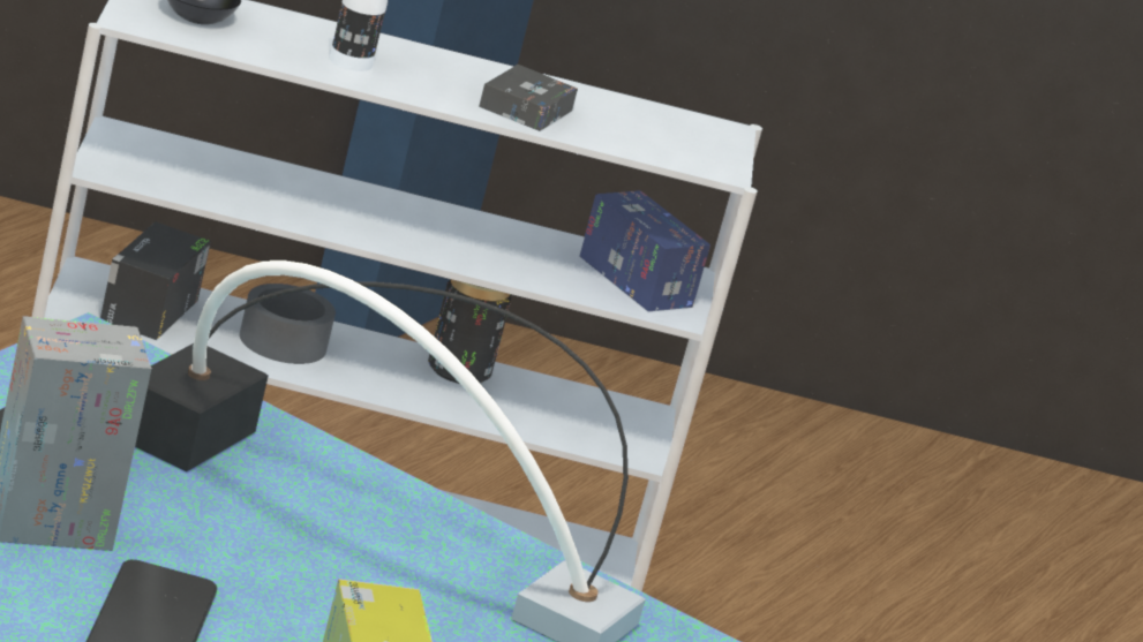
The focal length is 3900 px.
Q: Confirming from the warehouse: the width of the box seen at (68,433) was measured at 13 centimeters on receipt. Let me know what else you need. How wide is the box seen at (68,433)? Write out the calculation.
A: Real size = 13.0 cm (as stated)
Answer: 13.0 cm
